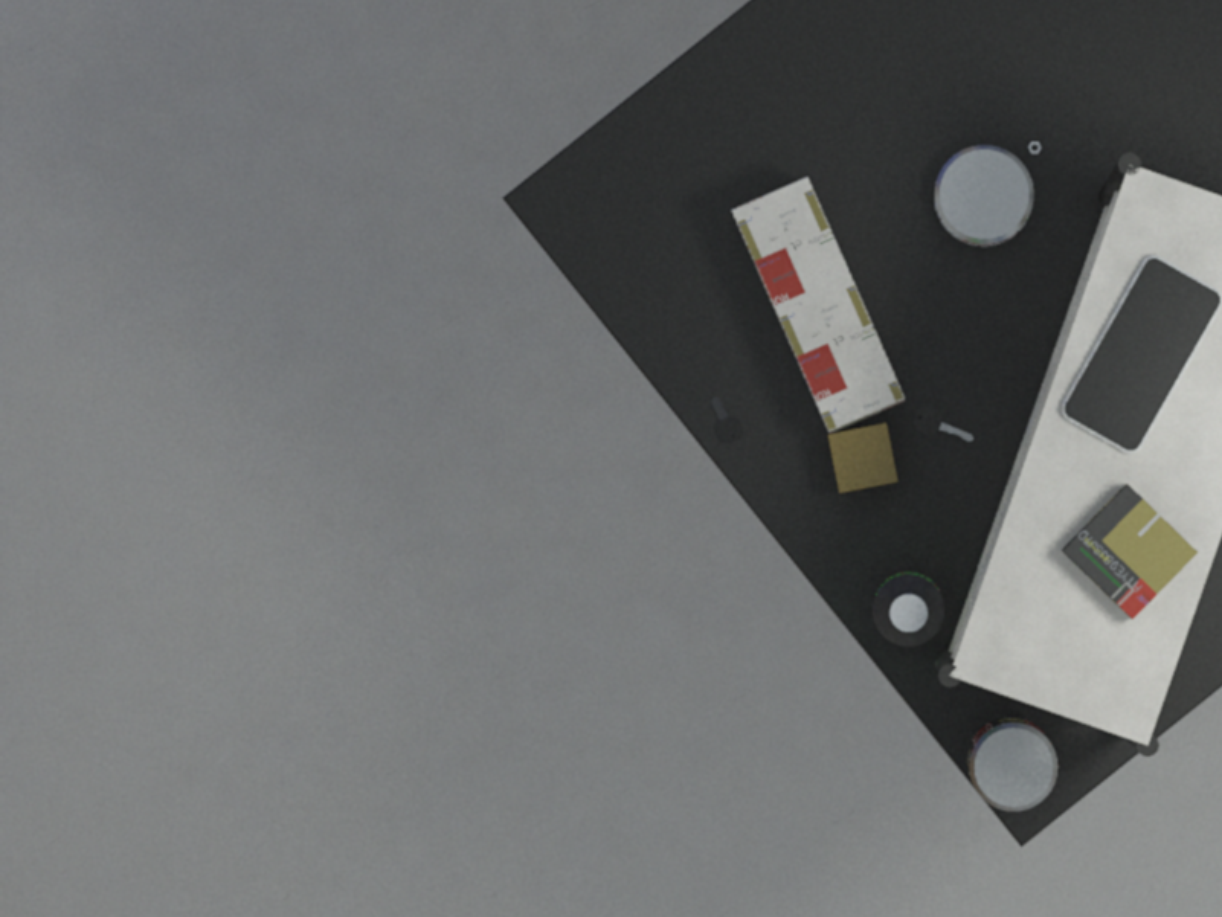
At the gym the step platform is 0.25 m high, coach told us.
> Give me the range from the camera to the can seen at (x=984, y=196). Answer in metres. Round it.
About 3.3 m
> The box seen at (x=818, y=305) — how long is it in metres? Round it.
About 0.2 m
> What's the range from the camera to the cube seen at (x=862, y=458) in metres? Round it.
About 3.3 m
